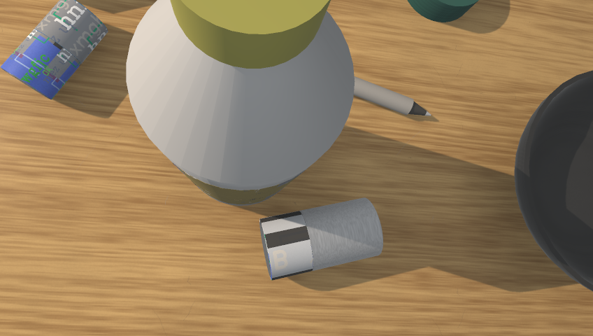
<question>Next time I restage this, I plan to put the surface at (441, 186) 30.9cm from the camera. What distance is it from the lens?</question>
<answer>Around 23.6cm</answer>
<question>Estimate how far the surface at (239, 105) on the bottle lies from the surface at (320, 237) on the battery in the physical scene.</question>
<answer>Around 11.8cm</answer>
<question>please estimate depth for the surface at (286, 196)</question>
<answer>Around 22cm</answer>
